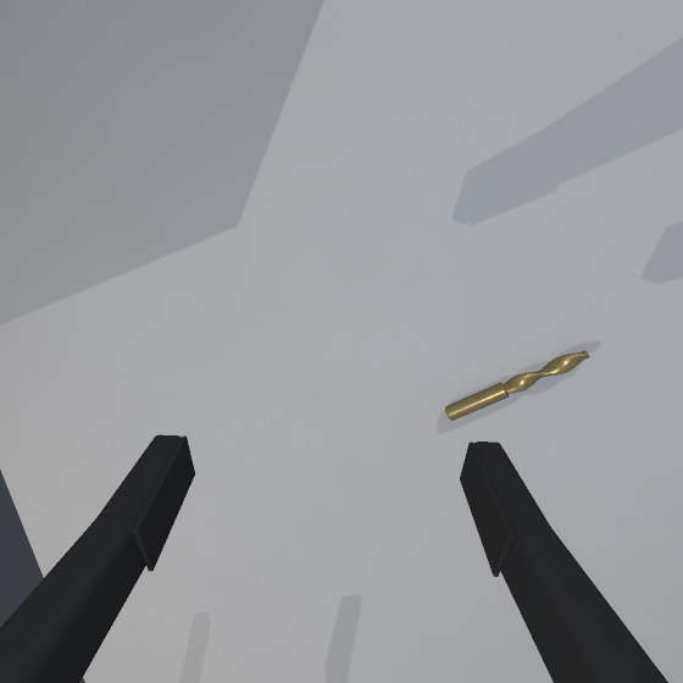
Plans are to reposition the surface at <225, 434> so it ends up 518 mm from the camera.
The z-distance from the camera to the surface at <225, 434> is 276 mm.
